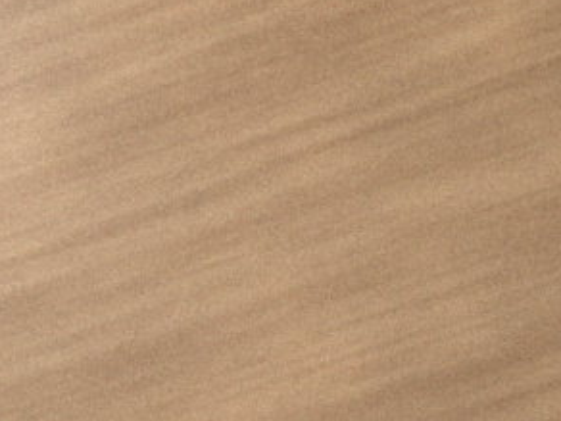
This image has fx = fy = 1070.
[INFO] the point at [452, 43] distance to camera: 11.8 inches
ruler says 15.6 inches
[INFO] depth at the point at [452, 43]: 15.6 inches
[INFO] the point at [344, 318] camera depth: 13.8 inches
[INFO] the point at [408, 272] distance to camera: 14 inches
